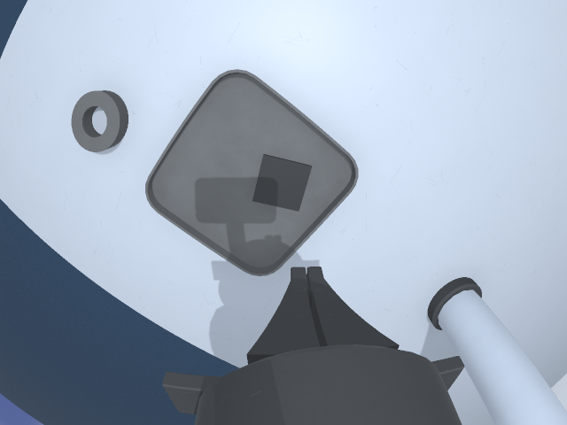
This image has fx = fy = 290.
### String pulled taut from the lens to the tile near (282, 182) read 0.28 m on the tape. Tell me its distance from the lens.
Measured from the camera, the tile near (282, 182) is 0.28 m away.

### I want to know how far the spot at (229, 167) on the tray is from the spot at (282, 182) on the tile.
From the spot at (229, 167) on the tray to the spot at (282, 182) on the tile it is 0.055 m.

